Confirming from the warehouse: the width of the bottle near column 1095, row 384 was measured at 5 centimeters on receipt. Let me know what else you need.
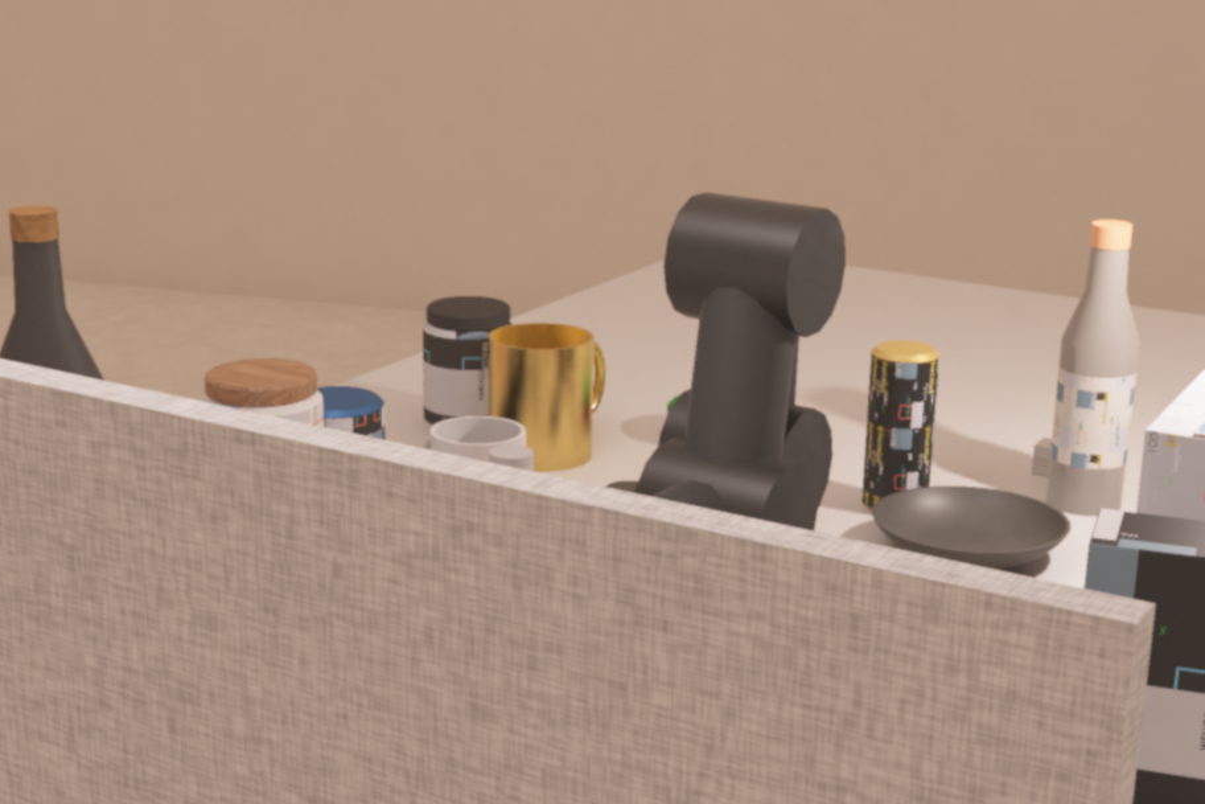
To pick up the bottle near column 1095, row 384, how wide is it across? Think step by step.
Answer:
Physical size ≈ 5.0 cm (from the question)
Answer: 5.0 cm
